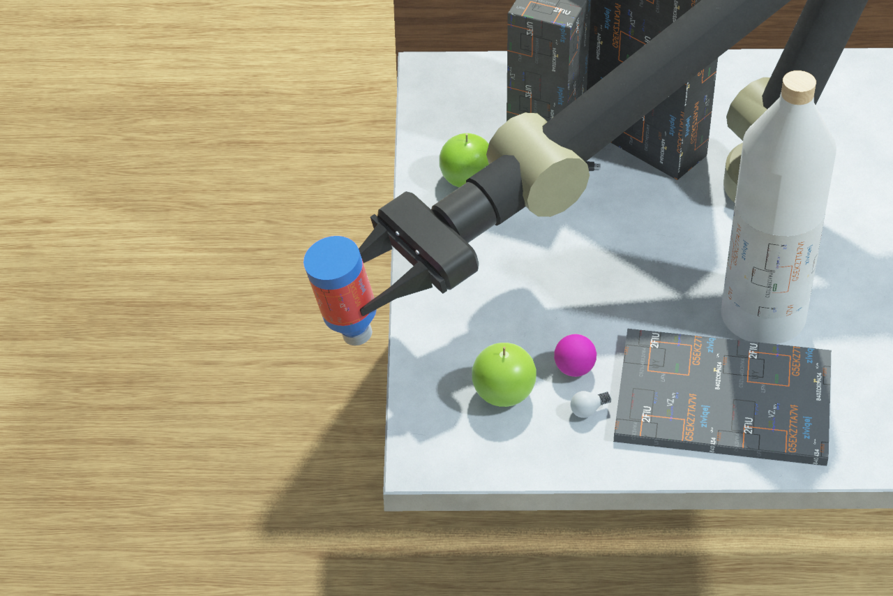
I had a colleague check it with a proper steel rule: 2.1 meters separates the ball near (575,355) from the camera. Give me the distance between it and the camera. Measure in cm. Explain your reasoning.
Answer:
Depth = 210.0 cm (as stated)
There's nothing to calculate: the depth is 210.0 cm.
